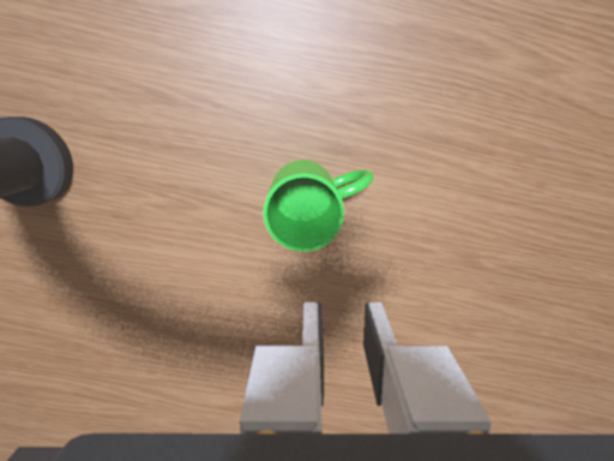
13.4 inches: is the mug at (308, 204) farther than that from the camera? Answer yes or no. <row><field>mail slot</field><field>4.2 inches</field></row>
Yes
